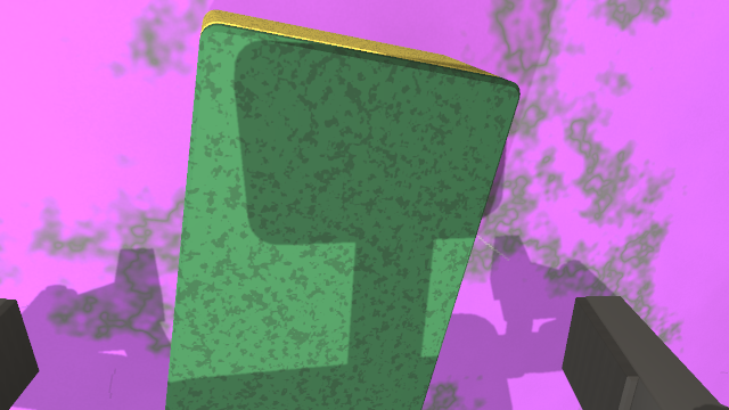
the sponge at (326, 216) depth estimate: 0.111 meters
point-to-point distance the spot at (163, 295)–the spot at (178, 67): 0.065 meters
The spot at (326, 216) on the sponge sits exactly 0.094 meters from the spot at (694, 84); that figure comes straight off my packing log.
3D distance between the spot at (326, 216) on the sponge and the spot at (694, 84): 0.094 meters
